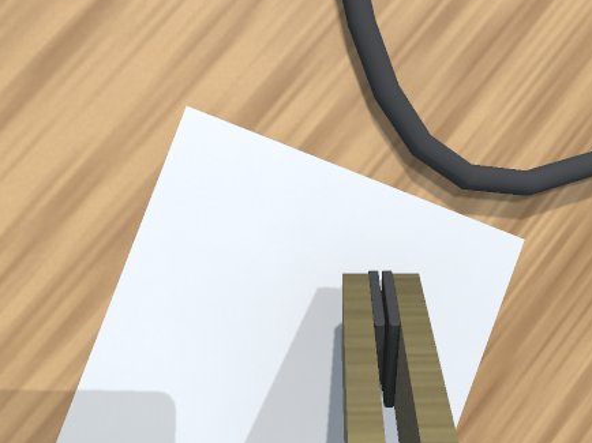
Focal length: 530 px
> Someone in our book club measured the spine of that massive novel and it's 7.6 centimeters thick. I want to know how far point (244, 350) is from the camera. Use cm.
12 centimeters.
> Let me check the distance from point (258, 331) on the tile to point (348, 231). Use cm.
They're about 3 centimeters apart.
